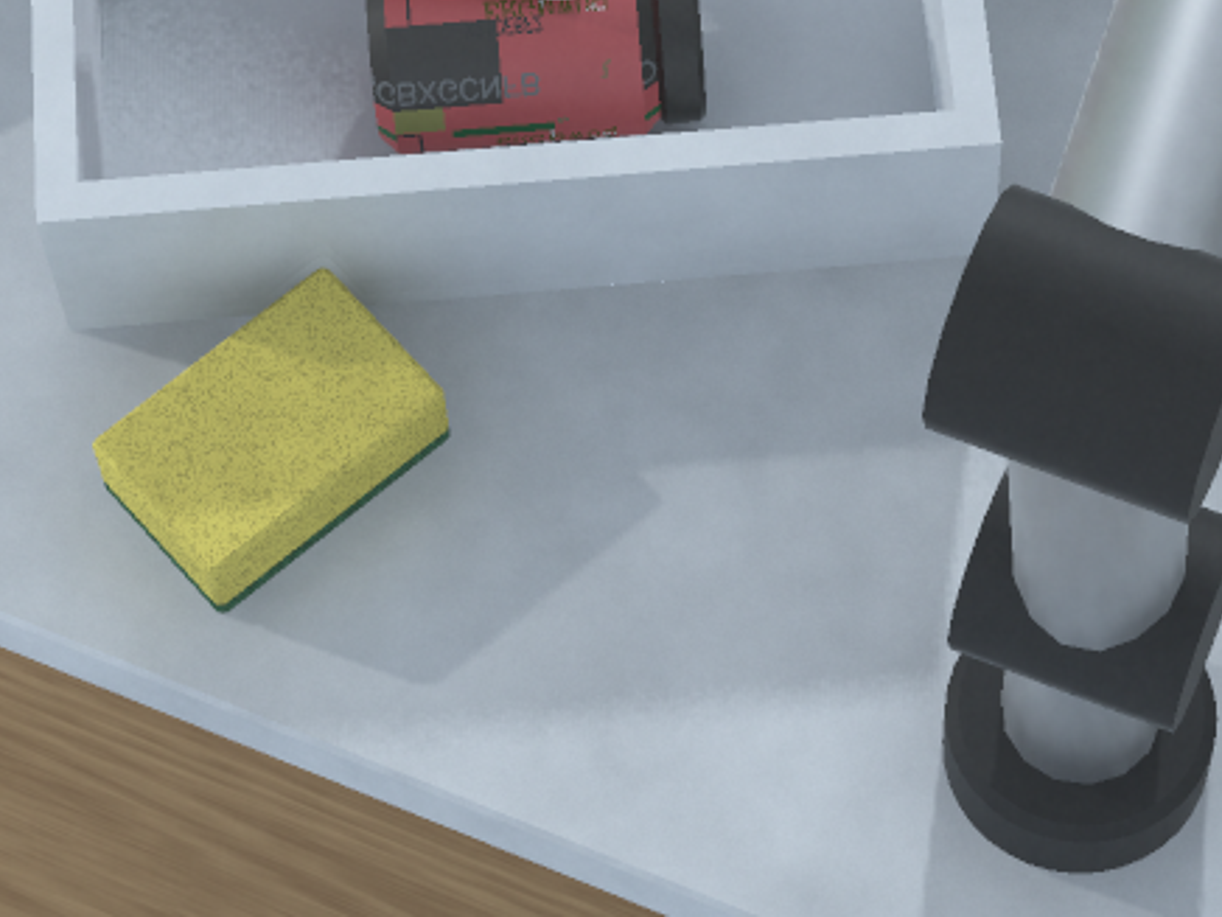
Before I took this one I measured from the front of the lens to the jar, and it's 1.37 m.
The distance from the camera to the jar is 1.37 m.
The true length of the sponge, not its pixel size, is 0.09 m.
